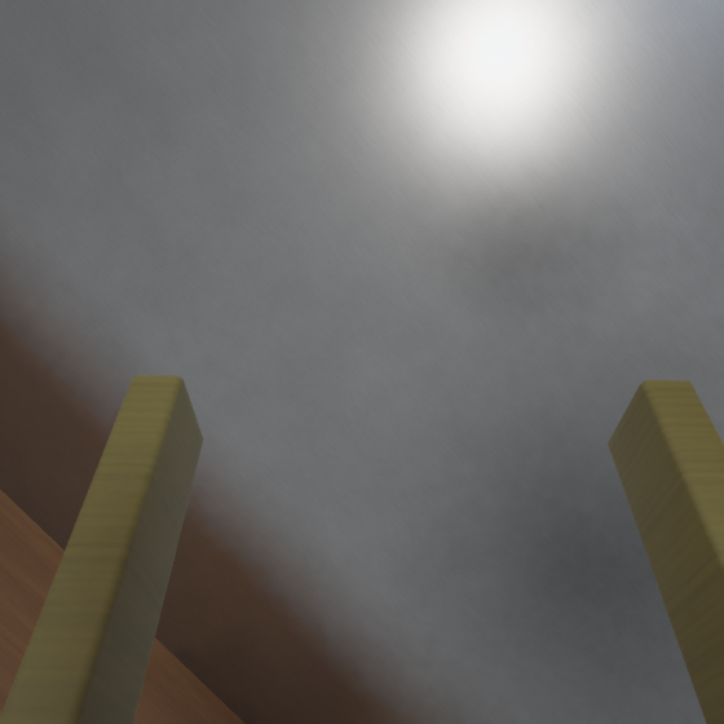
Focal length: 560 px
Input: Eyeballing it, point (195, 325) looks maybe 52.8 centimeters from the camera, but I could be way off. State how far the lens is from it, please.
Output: 38.8 centimeters
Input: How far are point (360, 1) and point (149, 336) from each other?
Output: 25.1 centimeters
